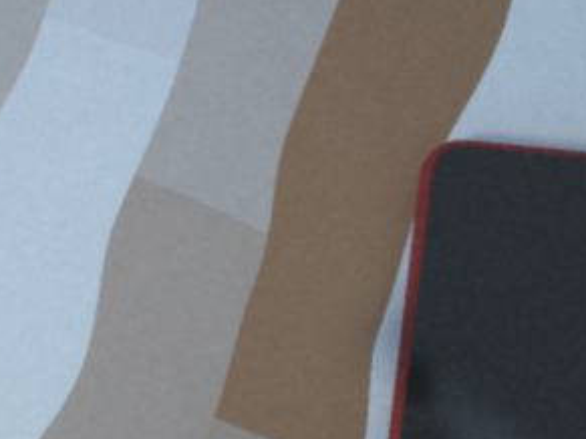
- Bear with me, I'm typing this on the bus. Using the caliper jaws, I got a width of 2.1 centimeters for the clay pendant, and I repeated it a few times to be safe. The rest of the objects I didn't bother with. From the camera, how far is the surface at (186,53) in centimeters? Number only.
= 16.5
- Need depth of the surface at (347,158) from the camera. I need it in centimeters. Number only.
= 16.3
